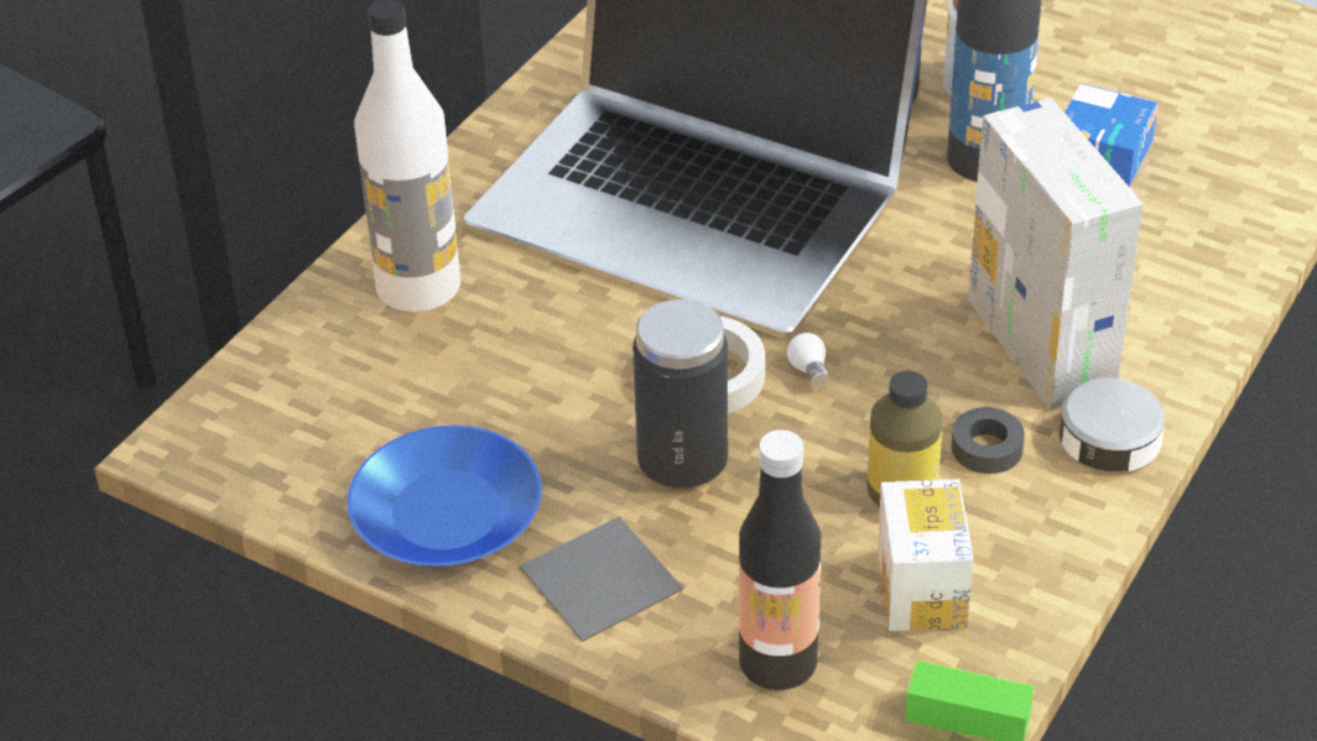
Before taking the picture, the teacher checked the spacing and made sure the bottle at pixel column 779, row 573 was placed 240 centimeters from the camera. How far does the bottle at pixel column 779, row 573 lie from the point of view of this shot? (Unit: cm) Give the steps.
Distance = 240.0 cm (as stated)
Answer: 240.0 cm
